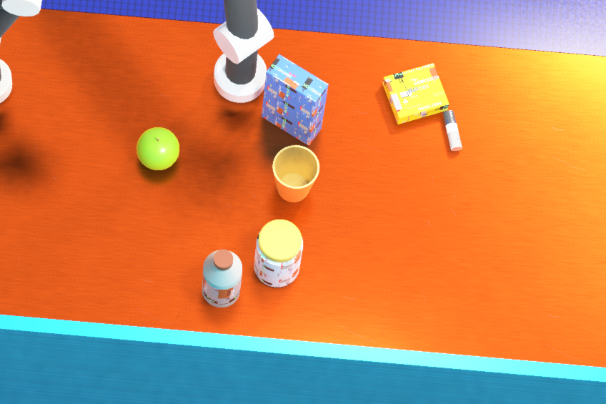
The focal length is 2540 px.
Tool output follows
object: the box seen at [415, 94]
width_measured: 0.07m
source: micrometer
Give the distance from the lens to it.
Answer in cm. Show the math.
True span = 7.0 cm (as stated)
Opposite edges: (389, 101), (442, 86)
Apparent span = √((442 - 389)² + (101 - 86)²) = 55 px
Depth = focal length × true span / apparent span = 2540 × 7.0 / 55 = 323.3 cm
